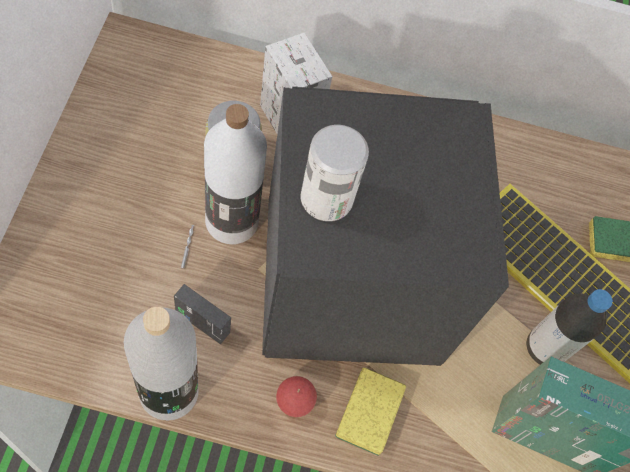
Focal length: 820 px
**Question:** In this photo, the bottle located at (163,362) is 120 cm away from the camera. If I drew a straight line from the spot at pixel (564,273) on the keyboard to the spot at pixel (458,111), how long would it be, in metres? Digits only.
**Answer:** 0.499

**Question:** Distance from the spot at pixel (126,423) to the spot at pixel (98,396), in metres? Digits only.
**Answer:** 1.078

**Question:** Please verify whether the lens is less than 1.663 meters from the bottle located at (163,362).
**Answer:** yes

